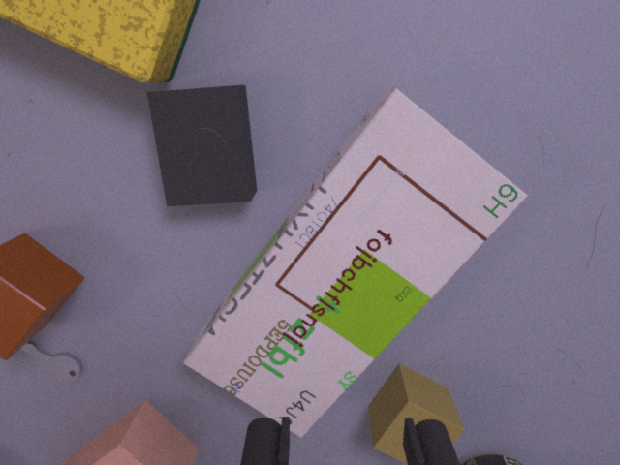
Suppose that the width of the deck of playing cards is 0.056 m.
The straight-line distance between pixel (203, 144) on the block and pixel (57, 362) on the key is 0.169 m.
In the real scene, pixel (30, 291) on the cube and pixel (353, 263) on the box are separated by 0.159 m, point to point.
